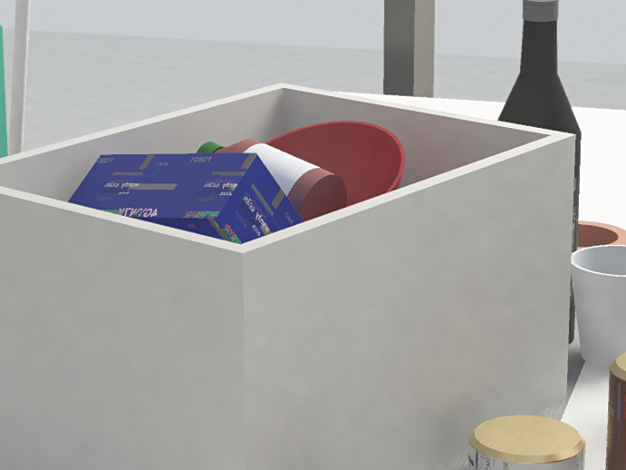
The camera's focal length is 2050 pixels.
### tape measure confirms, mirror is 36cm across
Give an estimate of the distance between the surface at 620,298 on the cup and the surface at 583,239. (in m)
0.28 m

